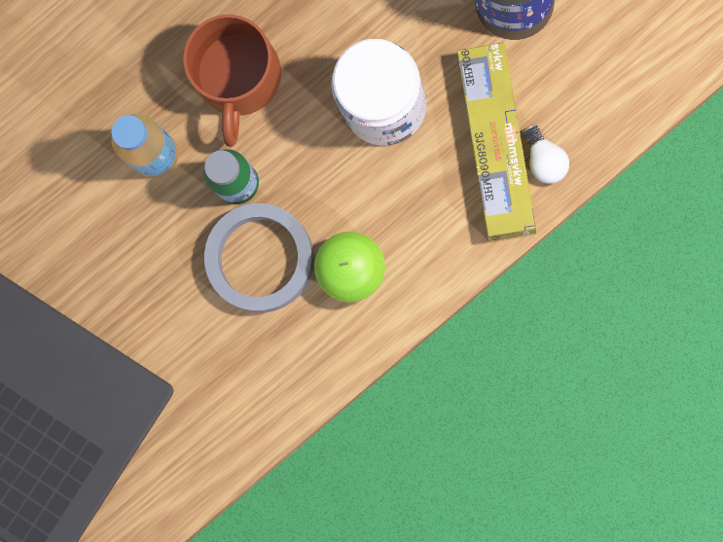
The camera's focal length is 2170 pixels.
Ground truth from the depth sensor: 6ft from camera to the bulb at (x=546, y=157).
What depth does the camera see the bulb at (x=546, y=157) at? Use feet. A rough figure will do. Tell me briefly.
The answer is 6ft.
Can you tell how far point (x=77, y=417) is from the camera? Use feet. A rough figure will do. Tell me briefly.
It's 6ft away.
